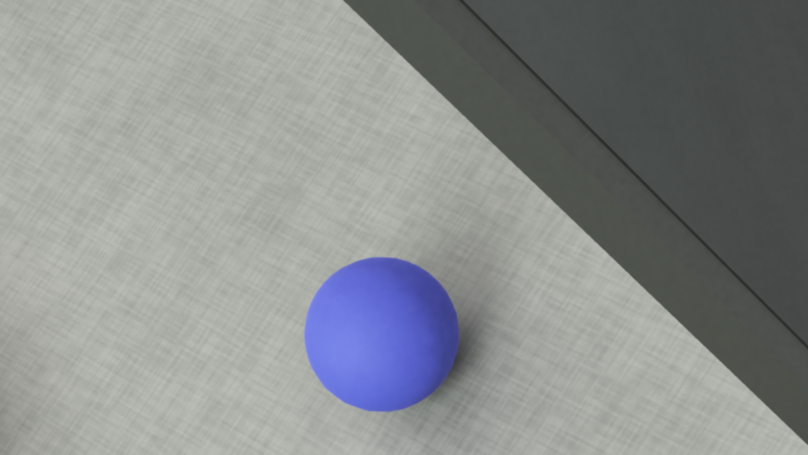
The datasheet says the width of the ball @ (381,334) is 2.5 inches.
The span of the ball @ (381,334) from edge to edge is 2.5 inches.
